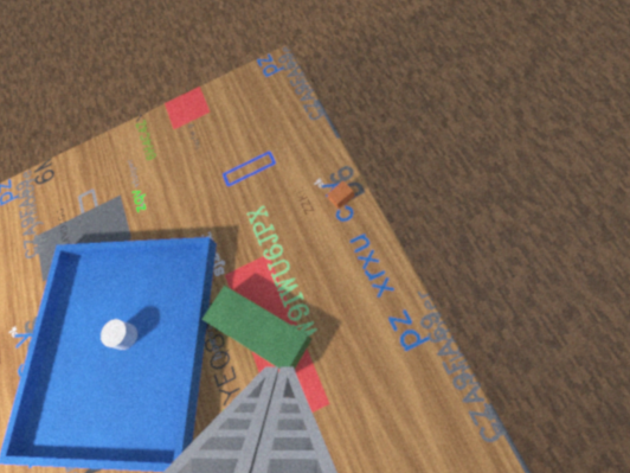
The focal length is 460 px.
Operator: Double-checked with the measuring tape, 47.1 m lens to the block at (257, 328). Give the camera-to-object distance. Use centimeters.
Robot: Roughly 47.1 centimeters. The 47.1 m figure must have the wrong number or unit.
